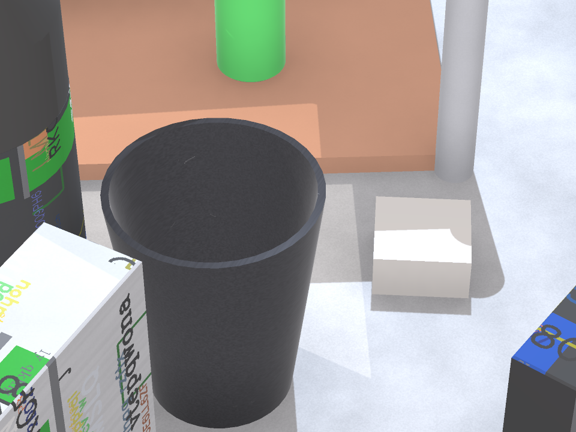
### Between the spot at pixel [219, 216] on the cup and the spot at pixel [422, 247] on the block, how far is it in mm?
93 mm

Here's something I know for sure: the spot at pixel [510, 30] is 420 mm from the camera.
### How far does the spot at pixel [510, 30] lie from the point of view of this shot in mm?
420 mm

